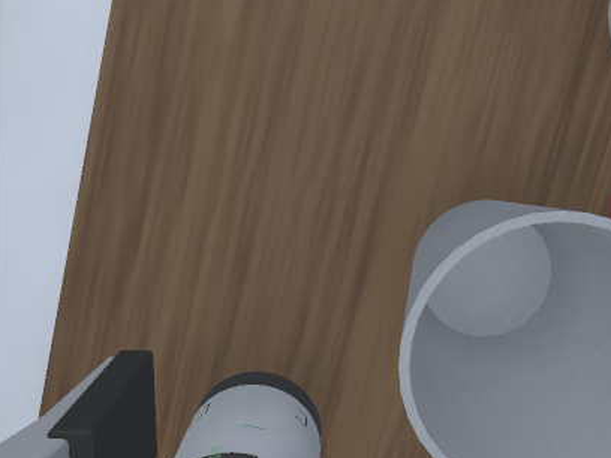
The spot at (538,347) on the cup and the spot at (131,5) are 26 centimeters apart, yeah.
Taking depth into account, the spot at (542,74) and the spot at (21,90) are 25.9 centimeters apart.
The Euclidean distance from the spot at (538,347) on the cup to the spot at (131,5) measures 26 centimeters.
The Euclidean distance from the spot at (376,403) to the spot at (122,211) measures 16.8 centimeters.
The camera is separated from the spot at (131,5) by 38.4 centimeters.
